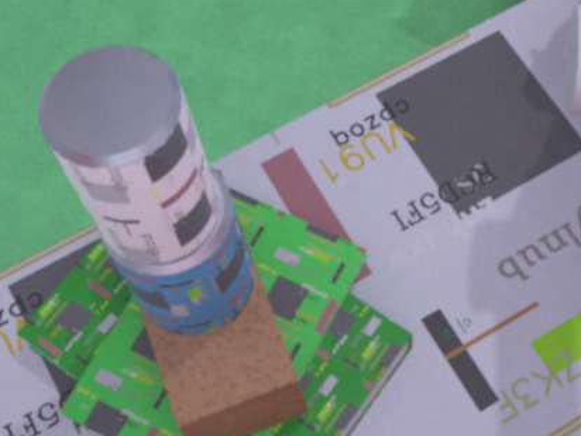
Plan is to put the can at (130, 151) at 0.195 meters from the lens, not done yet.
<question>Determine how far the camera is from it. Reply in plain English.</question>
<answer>It's about 0.536 meters away.</answer>
